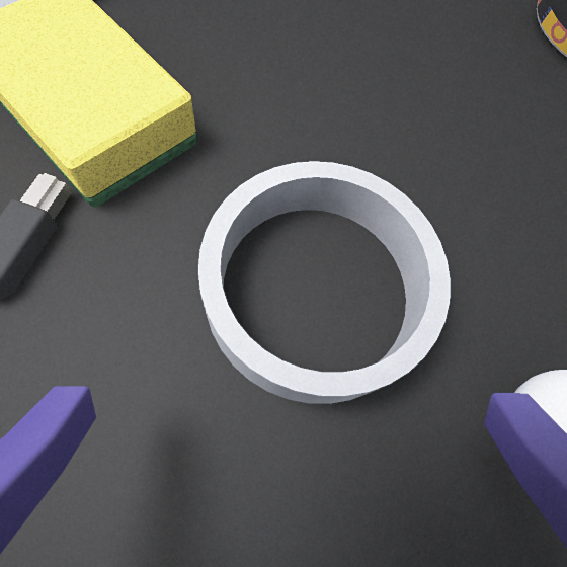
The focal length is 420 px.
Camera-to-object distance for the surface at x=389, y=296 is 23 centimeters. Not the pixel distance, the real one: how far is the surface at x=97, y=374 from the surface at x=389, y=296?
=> around 15.5 centimeters
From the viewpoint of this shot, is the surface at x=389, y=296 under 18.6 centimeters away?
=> no
